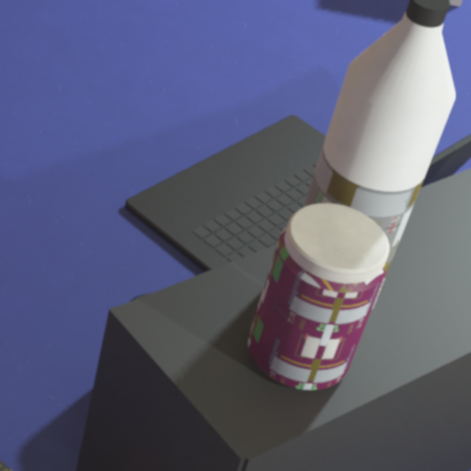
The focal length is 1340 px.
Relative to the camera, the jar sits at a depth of 1.056 meters.
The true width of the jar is 0.085 meters.
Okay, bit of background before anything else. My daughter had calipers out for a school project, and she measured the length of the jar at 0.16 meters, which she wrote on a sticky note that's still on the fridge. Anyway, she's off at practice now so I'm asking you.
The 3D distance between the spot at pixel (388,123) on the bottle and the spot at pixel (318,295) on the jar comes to 0.149 meters.
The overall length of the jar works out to 0.16 meters.
